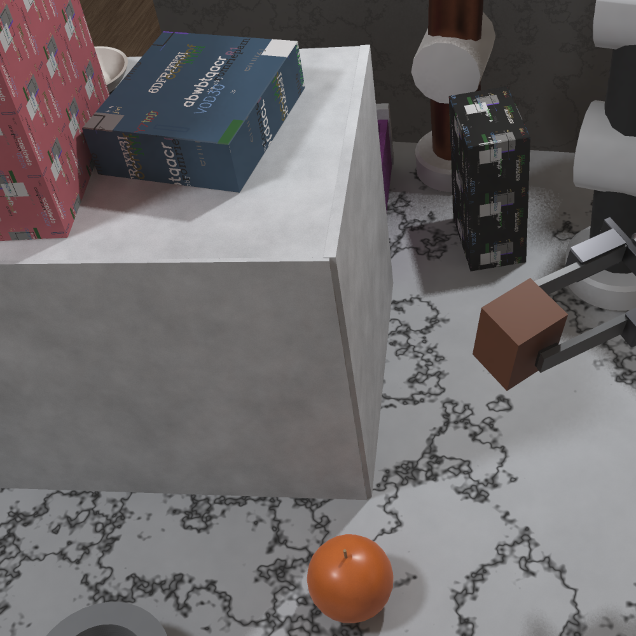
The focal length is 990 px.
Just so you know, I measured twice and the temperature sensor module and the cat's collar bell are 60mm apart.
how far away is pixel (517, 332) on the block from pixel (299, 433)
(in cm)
26.8
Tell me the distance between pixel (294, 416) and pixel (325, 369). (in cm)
6.9
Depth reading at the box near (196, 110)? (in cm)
76.5
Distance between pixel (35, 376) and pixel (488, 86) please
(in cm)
83.6
